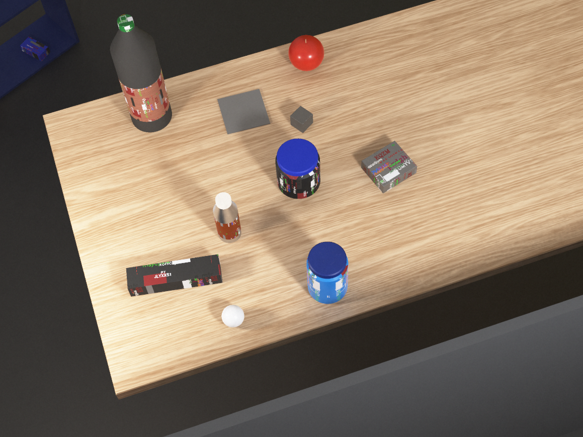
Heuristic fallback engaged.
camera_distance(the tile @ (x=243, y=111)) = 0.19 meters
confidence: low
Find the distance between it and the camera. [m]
2.12 meters
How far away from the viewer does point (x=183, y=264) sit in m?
1.91 meters
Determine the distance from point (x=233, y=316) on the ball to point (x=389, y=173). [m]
0.44 meters
